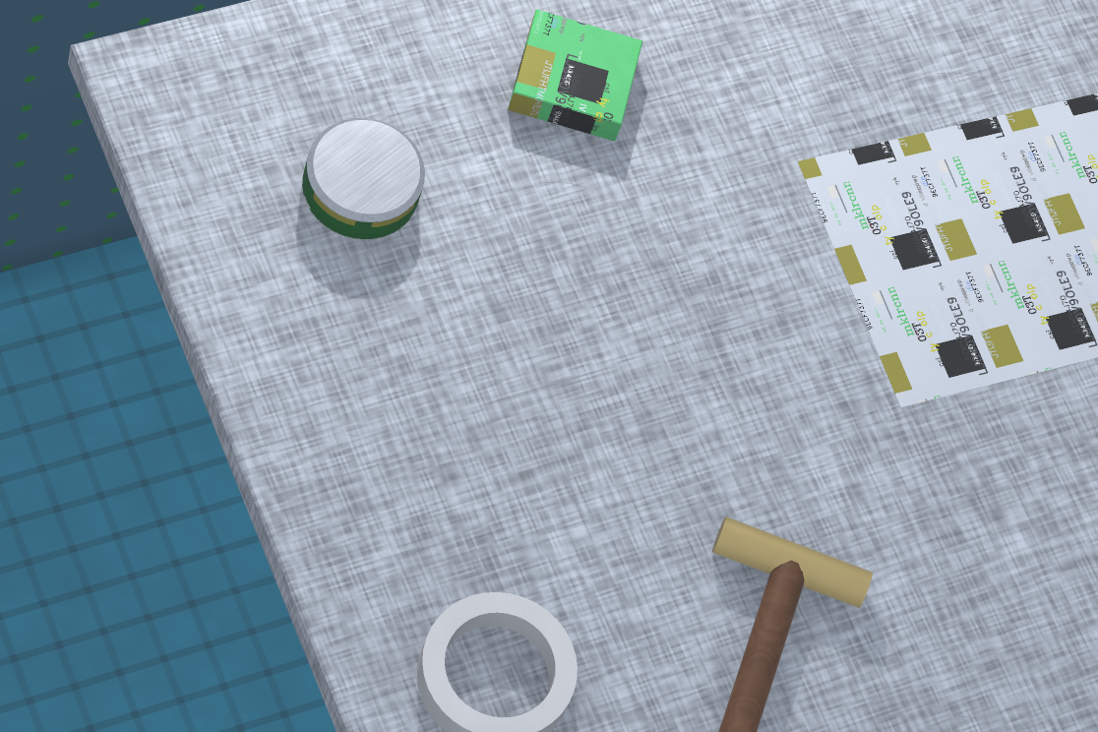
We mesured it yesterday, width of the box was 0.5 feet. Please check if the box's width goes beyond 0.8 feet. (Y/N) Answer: N
